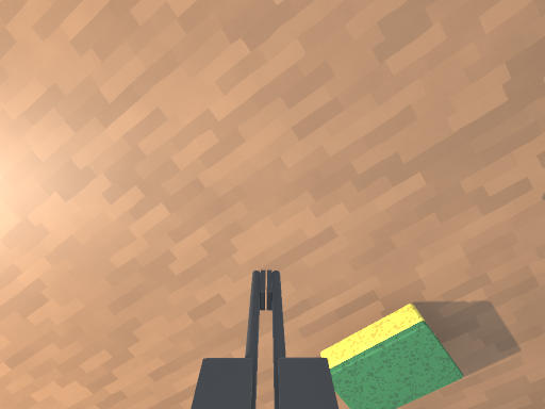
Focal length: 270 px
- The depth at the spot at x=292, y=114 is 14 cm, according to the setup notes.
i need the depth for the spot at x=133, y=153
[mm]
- 151 mm
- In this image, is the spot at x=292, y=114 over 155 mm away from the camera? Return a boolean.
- false
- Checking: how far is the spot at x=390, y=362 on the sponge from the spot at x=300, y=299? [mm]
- 61 mm
